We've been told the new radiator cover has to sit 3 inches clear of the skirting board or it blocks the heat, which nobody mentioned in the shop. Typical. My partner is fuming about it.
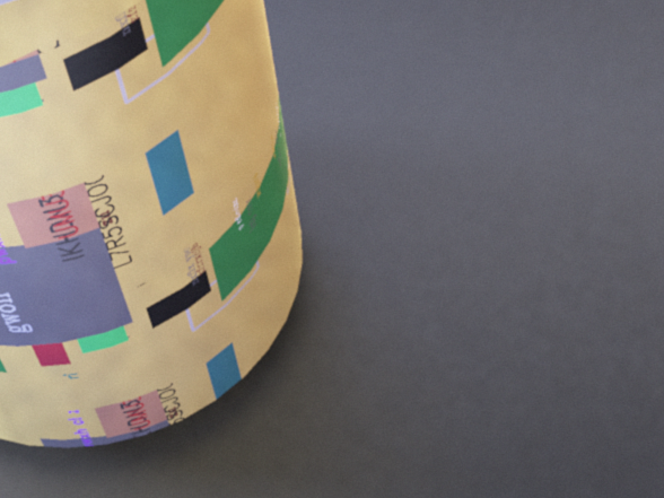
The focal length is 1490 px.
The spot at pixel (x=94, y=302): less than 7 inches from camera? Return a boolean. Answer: False
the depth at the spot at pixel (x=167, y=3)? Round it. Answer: 8 inches
